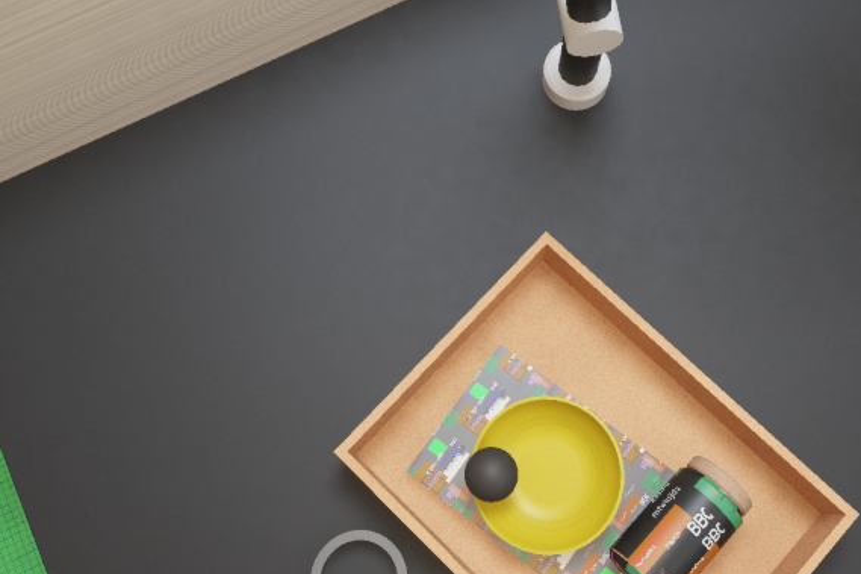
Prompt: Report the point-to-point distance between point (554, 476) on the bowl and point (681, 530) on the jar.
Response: About 138 millimetres

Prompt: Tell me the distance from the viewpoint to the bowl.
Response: About 988 millimetres

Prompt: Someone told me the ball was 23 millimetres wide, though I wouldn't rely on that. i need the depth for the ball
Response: About 926 millimetres

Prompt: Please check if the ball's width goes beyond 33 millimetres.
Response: Yes

